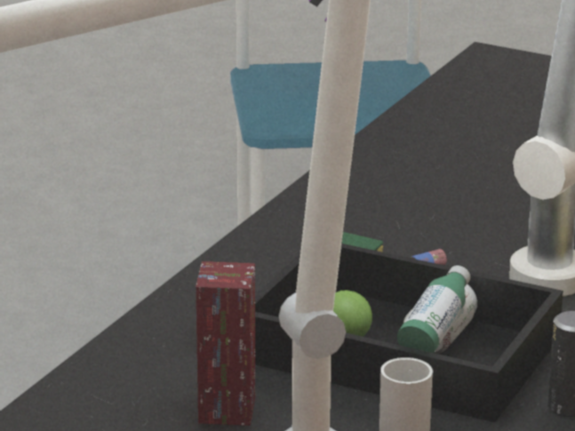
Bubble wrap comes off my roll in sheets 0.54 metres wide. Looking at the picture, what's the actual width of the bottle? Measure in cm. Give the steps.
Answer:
Distance ≈ 272.2 cm
Edge pixels: (420, 298), (453, 320)
Size in pixels = √((453 − 420)² + (320 − 298)²) = 40 px
Focal length ≈ 2030 px
True size = distance × size in pixels ÷ focal length = 272.2 × 40 ÷ 2030 = 5.4 cm
